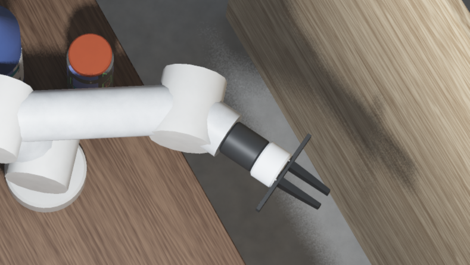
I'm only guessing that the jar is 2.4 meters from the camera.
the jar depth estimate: 3.19 meters
